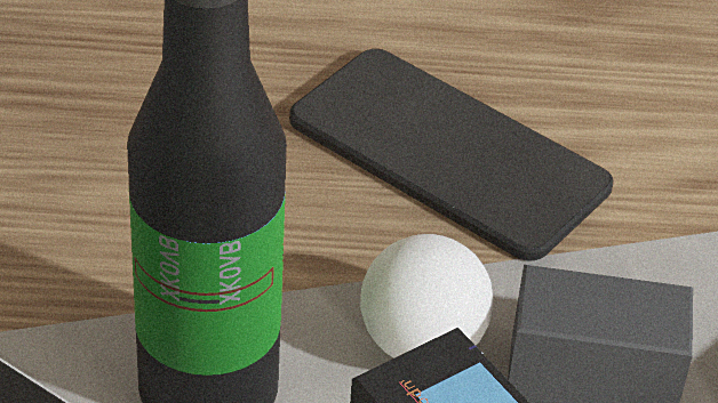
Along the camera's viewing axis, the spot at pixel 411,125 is 91.1 cm out.
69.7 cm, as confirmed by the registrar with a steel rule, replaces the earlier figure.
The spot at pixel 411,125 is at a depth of 69.7 cm.
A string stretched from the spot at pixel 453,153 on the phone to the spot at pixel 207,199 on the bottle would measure 18.5 cm.
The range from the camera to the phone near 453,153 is 68.7 cm.
